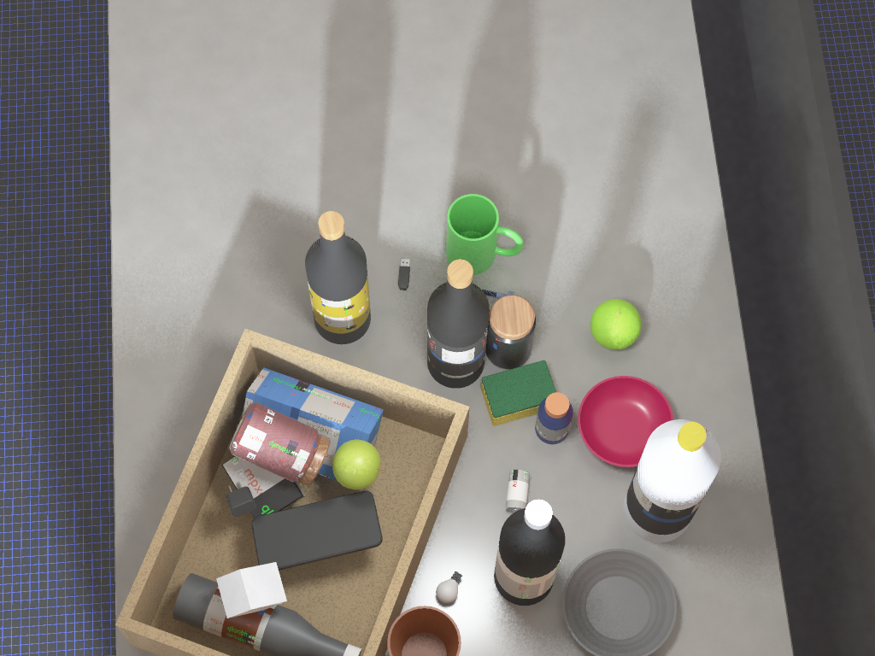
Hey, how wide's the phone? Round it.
Around 7 cm.
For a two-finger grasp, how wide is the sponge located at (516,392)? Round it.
Around 6 cm.
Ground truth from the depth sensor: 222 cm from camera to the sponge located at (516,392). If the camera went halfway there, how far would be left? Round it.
111 cm.
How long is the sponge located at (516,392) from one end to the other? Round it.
Around 9 cm.
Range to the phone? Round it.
Around 211 cm.
